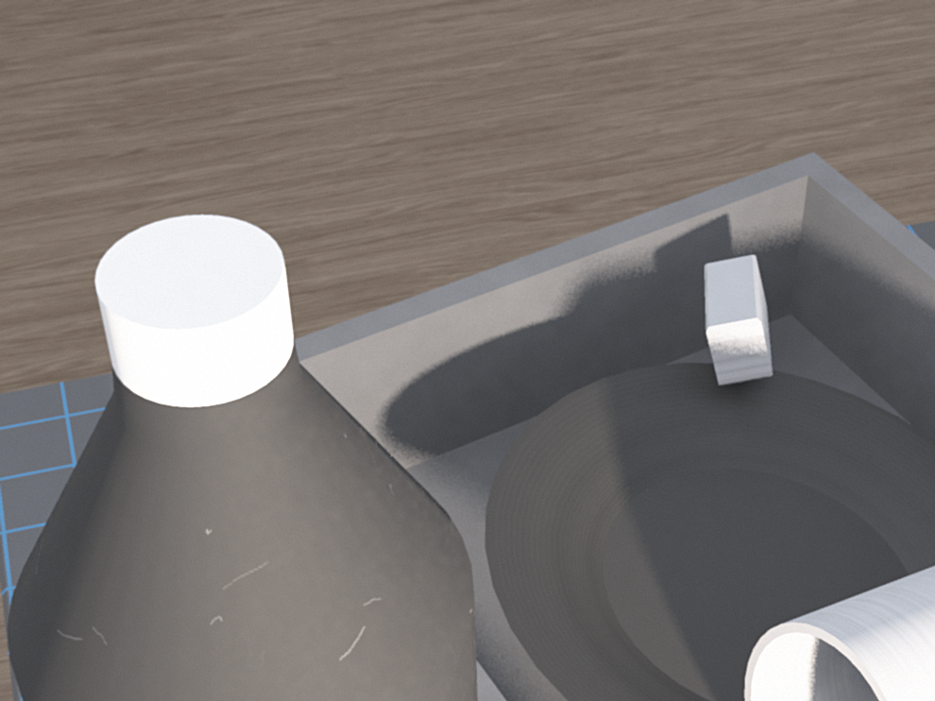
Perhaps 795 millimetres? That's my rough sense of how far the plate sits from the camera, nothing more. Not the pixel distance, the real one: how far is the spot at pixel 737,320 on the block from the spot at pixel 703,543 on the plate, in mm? 82 millimetres.
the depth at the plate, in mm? 612 millimetres.
